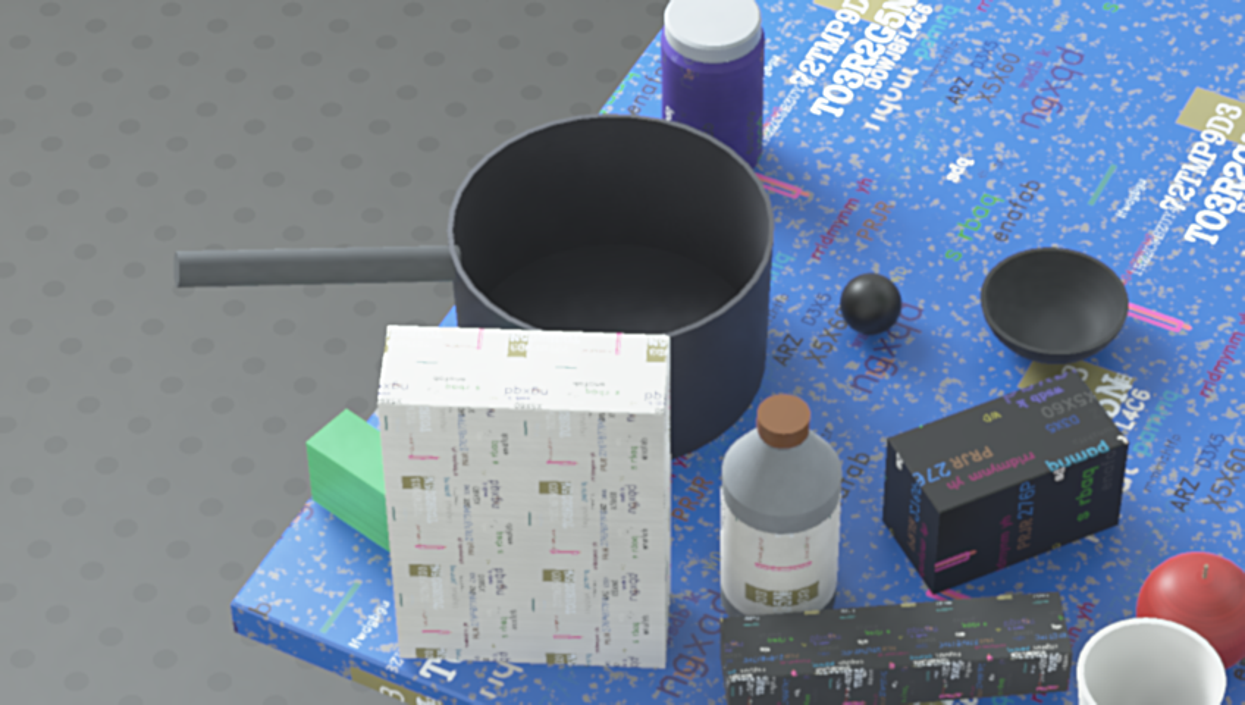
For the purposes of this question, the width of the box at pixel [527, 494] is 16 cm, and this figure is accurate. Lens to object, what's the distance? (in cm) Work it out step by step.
Actual size = 16.0 cm, as given
Edge pixels: (385, 492), (668, 502)
Size in the image = √((668 − 385)² + (502 − 492)²) = 283 px
Focal length ≈ 3750 px
Distance from the camera = focal length × actual size ÷ size in the image = 3750 × 16.0 ÷ 283 = 212.0 cm
